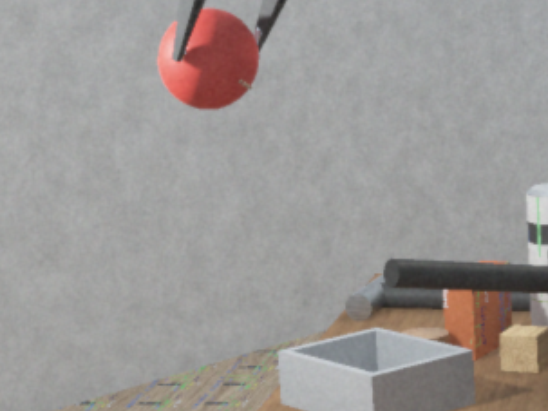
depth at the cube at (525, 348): 1.7 metres
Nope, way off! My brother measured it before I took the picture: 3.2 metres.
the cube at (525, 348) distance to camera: 3.2 metres
